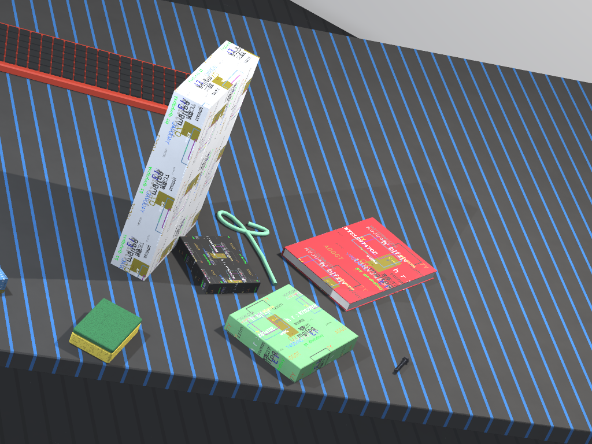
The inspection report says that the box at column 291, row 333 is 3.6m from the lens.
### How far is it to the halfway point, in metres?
1.8m

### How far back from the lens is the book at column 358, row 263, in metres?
3.83m

